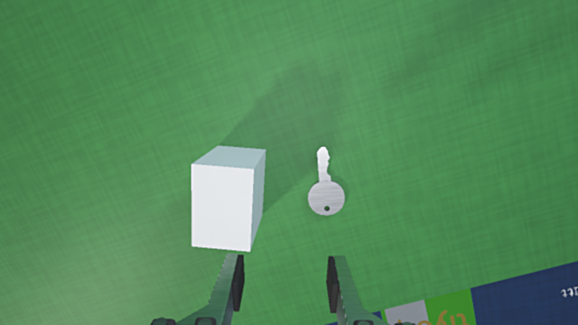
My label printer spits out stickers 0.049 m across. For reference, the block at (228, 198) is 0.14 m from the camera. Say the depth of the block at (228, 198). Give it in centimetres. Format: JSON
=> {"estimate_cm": 14}
